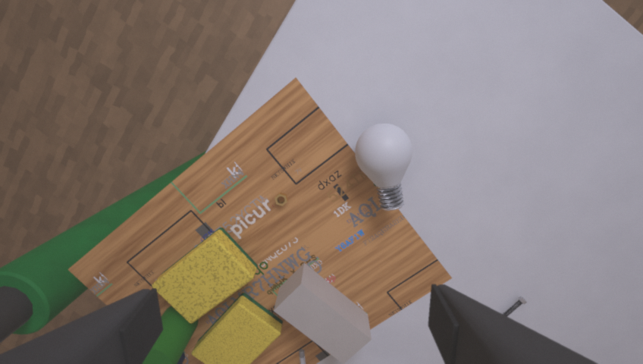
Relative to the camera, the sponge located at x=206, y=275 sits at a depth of 400 millimeters.
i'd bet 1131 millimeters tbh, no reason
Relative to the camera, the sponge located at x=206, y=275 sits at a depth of 400 millimeters.
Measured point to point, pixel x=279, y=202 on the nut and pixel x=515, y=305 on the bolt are 312 millimeters apart.
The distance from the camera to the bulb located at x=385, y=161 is 329 millimeters.
